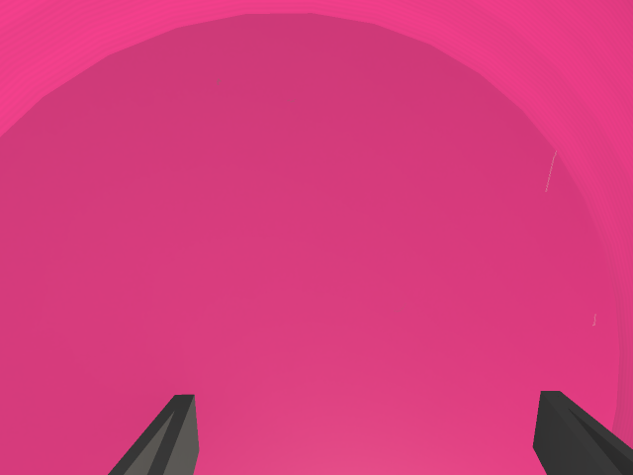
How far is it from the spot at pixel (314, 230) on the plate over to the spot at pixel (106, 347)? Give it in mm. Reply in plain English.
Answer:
The segment joining the spot at pixel (314, 230) on the plate and the spot at pixel (106, 347) has a length of 45mm.
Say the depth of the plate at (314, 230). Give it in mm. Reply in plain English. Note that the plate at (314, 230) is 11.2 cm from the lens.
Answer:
In camera coordinates, the plate at (314, 230) has a depth of 112mm.
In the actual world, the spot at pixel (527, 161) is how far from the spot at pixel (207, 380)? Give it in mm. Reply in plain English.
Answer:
The distance from the spot at pixel (527, 161) to the spot at pixel (207, 380) is 86mm.
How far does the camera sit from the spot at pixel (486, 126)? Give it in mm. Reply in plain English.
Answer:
The depth at the spot at pixel (486, 126) is 124mm.
